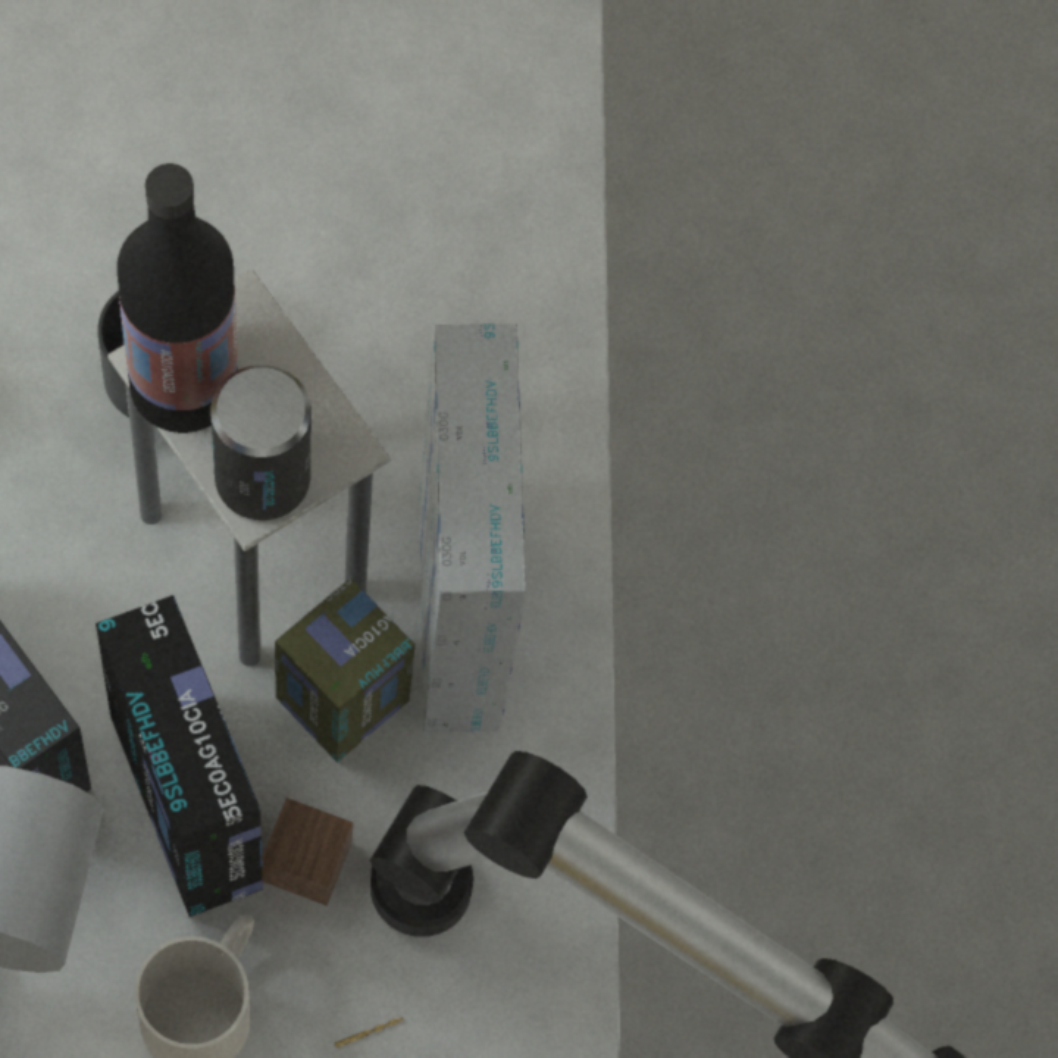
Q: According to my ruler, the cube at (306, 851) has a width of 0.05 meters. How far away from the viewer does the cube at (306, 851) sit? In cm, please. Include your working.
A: Actual size ≈ 5.0 cm (as stated)
Endpoints: (271, 838), (342, 865)
Apparent size = sqrt((342 - 271)^2 + (865 - 838)^2) = 76 px
Focal length ≈ 3400 px
Distance from the camera = focal length * actual size / apparent size = 3400 * 5.0 / 76 = 223.7 cm
